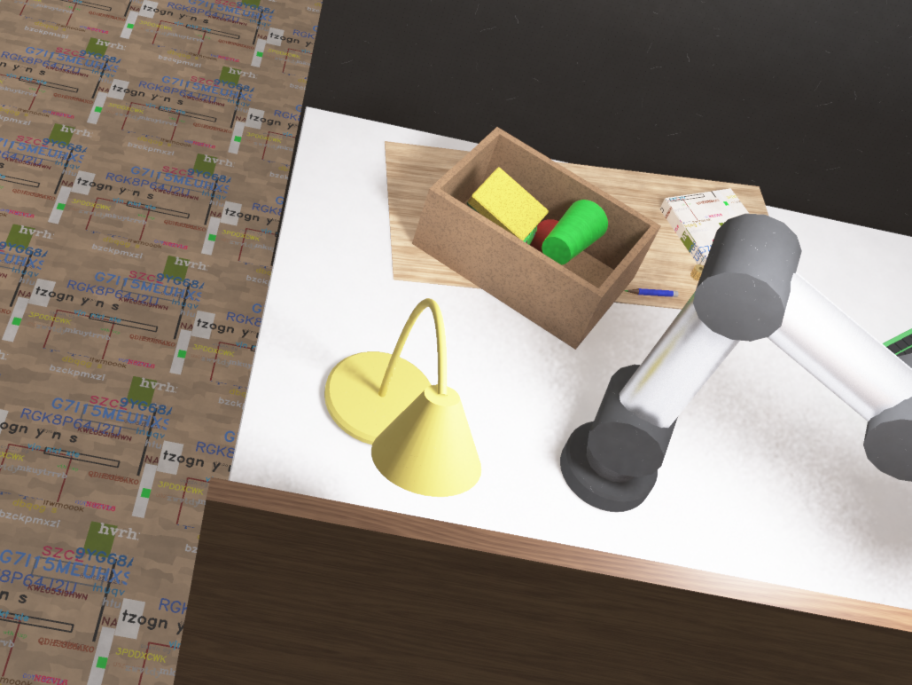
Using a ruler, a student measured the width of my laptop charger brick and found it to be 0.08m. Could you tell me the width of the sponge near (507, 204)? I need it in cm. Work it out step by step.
Depth ≈ 185.7 cm
Endpoints: (482, 185), (532, 229)
Span in the image = sqrt((532 - 482)^2 + (229 - 185)^2) = 67 px
Focal length ≈ 1250 px
True span = depth * span in the image / focal length = 185.7 * 67 / 1250 = 10.0 cm
